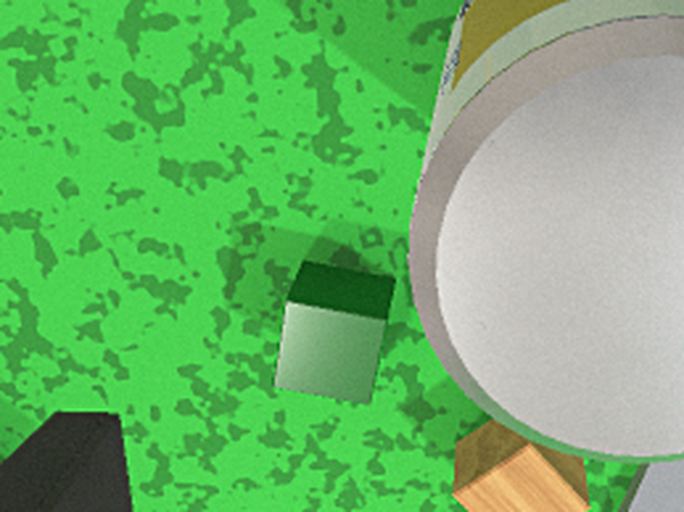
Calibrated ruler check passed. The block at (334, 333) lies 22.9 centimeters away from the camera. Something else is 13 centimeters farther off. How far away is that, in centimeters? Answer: 35.9 centimeters
